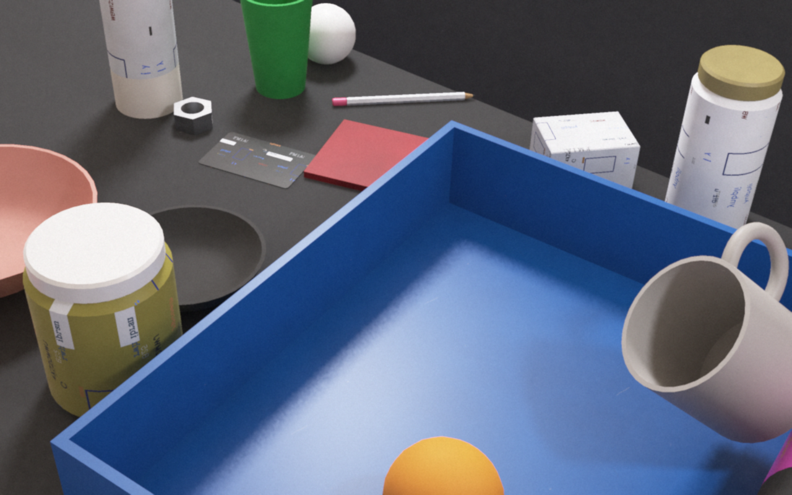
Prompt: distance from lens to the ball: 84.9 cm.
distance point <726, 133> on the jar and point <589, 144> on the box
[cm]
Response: 9.5

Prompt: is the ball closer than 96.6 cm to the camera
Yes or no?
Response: yes

